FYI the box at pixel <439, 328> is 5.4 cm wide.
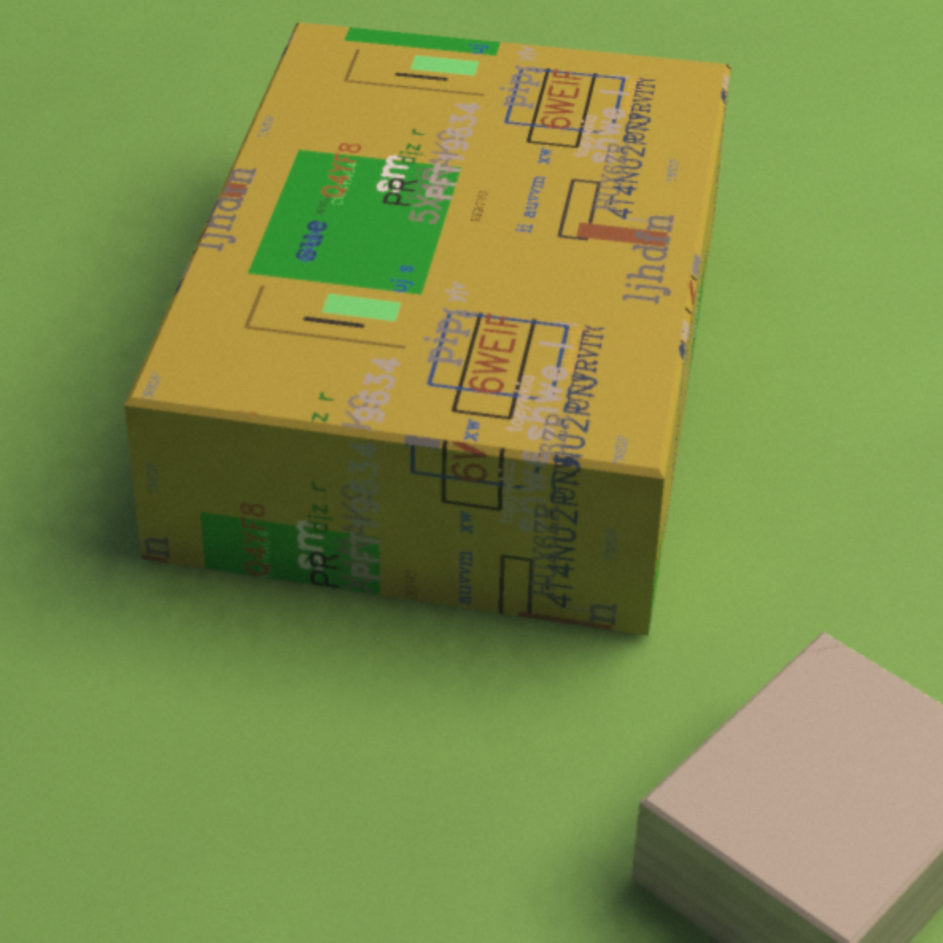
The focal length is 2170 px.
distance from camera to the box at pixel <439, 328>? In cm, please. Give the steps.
Actual span: about 5.4 cm, as given
Edge pixels: (183, 273), (692, 350)
Span in pixels = sqrt((692 - 183)^2 + (350 - 273)^2) = 515 px
Distance = focal length * actual span / span in pixels = 2170 * 5.4 / 515 = 22.8 cm
